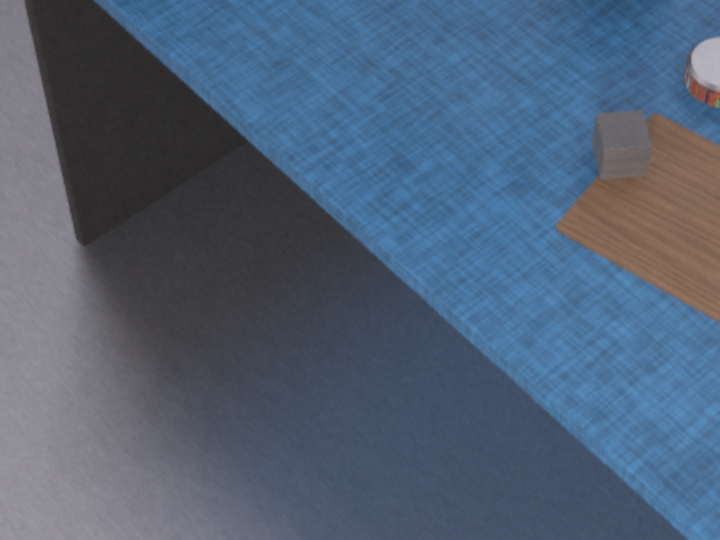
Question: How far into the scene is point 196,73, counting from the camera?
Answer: 2.13 meters

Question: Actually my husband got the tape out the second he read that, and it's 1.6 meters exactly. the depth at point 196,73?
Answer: 1.6 meters

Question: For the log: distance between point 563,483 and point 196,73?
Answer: 0.61 meters

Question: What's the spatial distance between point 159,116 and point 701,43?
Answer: 0.69 meters

